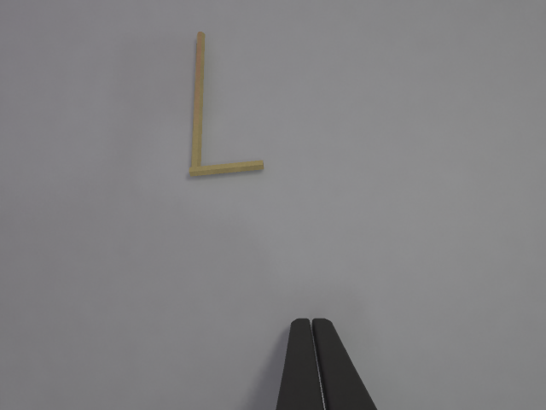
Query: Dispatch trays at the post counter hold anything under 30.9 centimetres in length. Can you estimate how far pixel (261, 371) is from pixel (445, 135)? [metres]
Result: 0.105 m.
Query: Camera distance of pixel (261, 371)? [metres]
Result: 0.097 m.
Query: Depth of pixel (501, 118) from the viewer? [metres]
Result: 0.124 m.
